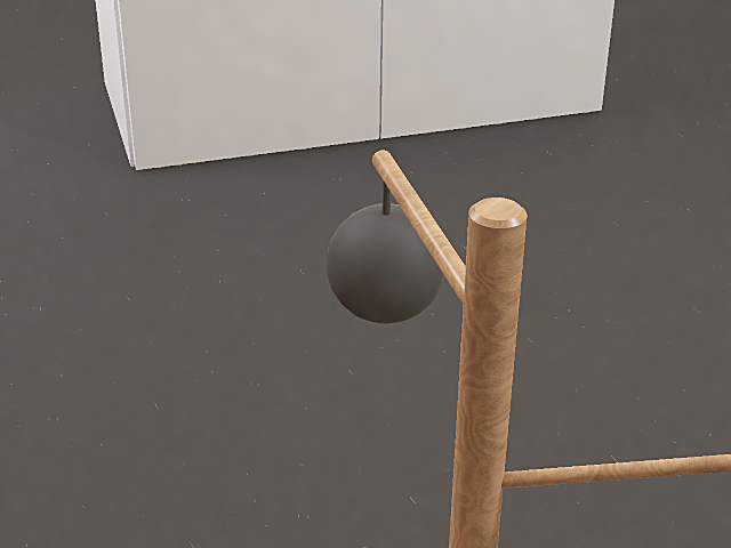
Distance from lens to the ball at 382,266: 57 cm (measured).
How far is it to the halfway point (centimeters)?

That would be 28.5 cm.

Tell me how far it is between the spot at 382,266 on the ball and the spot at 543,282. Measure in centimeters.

I get 56.4 cm.

